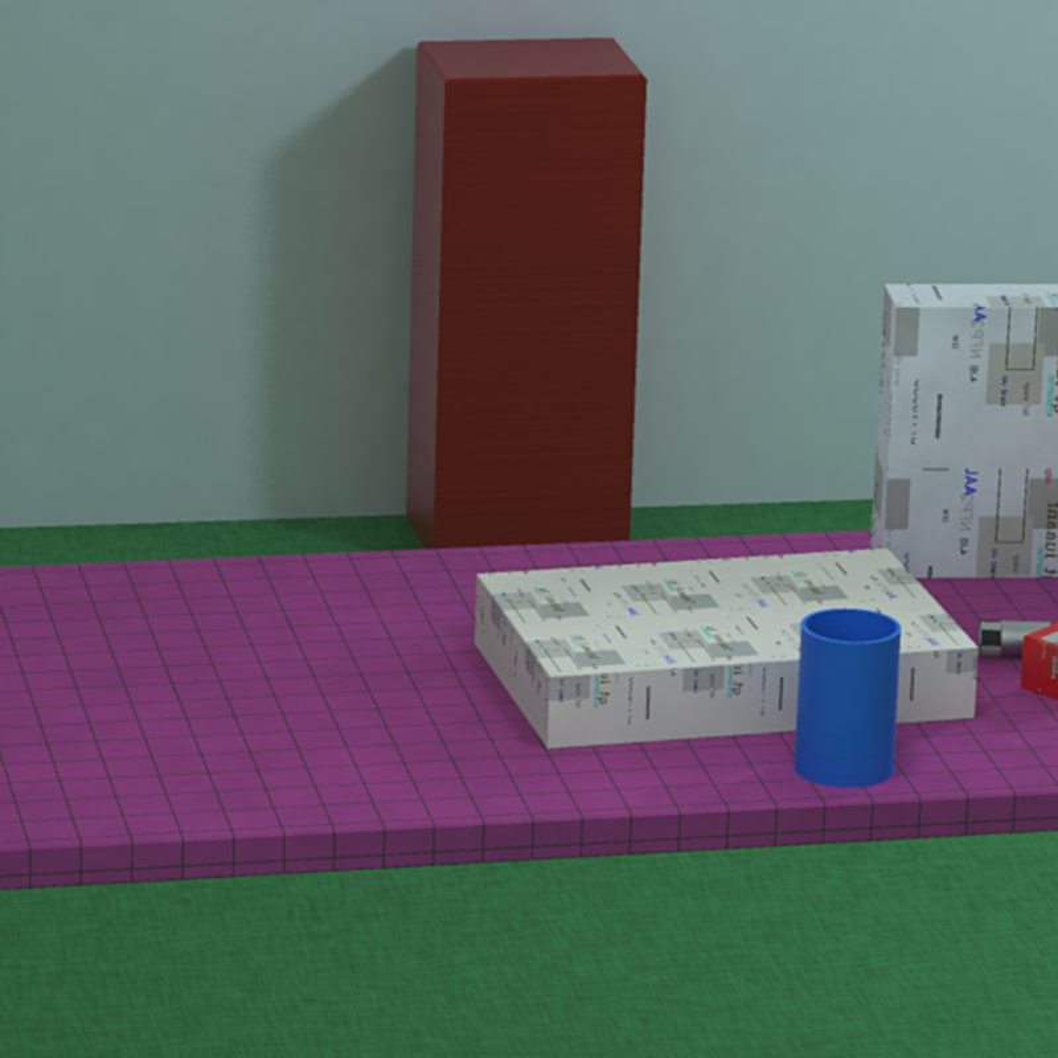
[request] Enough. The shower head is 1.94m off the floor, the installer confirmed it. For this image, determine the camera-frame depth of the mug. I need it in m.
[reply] 3.91
